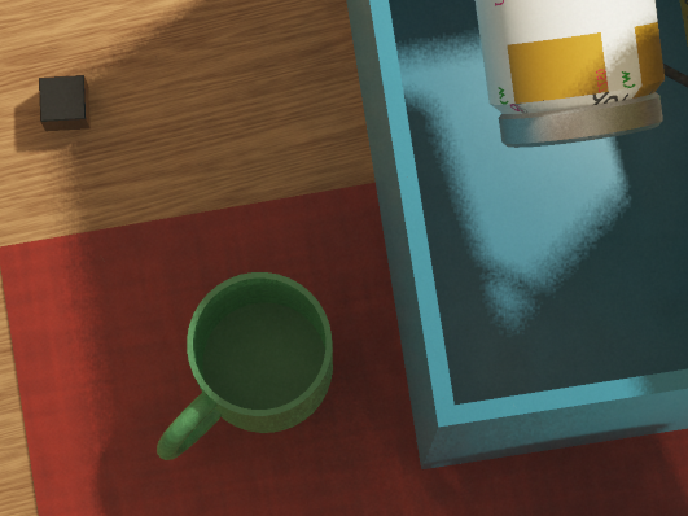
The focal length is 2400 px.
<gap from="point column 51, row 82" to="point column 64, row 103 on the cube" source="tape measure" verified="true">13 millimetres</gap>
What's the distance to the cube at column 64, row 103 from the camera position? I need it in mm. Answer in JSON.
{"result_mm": 1243}

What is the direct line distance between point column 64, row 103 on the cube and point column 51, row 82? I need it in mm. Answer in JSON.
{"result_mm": 13}

